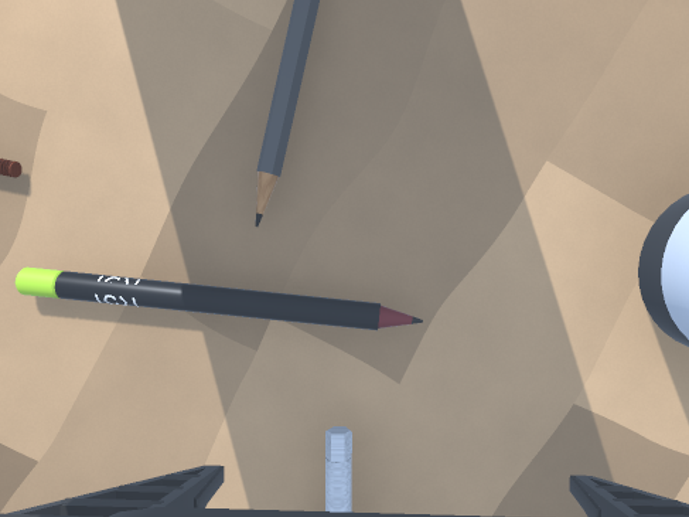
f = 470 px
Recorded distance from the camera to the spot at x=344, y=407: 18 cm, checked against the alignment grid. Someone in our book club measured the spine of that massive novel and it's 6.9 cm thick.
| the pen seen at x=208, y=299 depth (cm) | 17.2 |
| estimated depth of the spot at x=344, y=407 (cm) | 18 |
